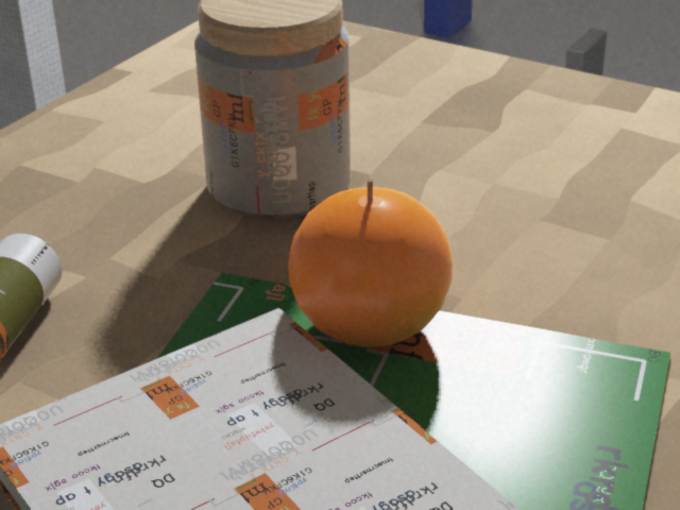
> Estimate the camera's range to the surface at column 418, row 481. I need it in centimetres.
44.7
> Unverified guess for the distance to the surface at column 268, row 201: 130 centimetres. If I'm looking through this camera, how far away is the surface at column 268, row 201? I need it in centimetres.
62.9
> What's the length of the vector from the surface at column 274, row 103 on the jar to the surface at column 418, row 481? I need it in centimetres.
22.7
